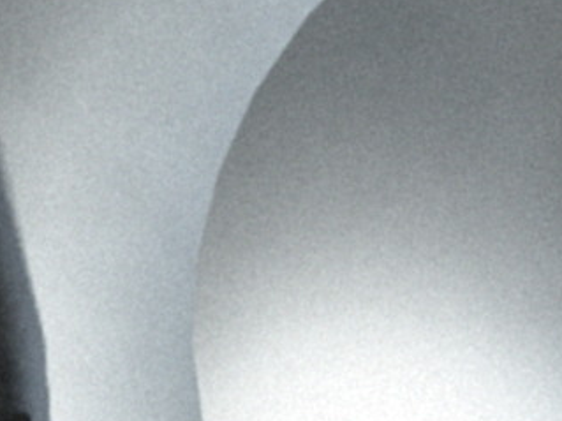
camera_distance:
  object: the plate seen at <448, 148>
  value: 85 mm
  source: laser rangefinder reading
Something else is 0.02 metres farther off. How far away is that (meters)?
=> 0.105 metres
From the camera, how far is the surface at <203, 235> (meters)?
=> 0.089 metres
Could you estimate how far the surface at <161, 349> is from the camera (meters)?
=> 0.092 metres
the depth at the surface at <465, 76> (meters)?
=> 0.083 metres
